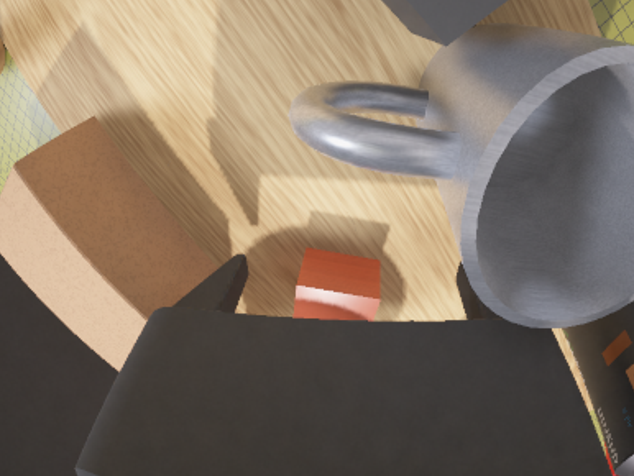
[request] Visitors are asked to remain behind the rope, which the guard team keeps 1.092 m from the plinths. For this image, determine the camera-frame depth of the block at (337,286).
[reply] 0.143 m.
